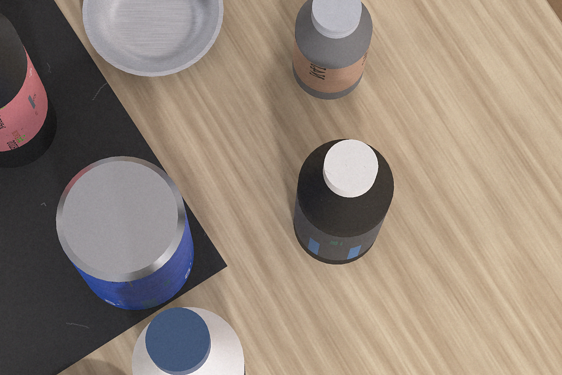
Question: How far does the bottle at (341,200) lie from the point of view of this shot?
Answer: It's roughly 737 millimeters from the lens.

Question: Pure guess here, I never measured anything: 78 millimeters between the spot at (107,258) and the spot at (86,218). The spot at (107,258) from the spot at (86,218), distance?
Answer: ~26 millimeters

